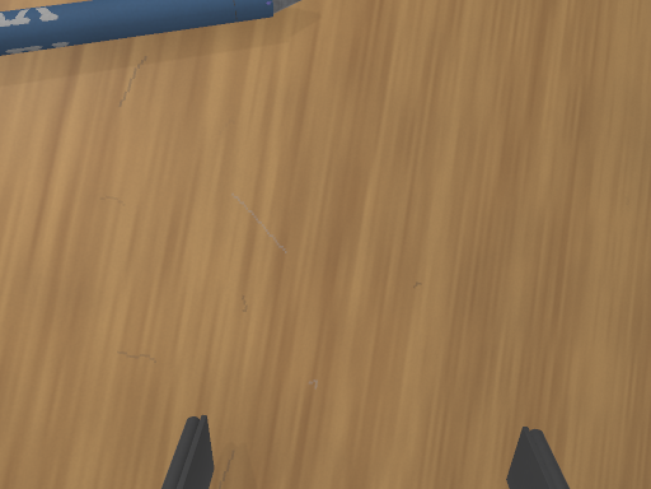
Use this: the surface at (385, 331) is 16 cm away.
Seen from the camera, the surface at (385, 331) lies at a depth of 16 cm.
